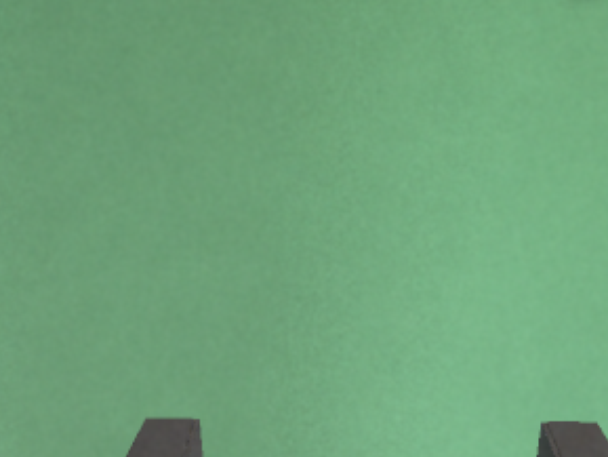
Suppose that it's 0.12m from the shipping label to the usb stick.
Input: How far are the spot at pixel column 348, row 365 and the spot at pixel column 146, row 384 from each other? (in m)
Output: 0.09
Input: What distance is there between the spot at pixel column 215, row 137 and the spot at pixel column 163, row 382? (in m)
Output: 0.11
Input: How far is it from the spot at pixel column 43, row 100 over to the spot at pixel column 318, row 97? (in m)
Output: 0.12
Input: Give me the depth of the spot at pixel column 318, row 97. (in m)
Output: 0.32
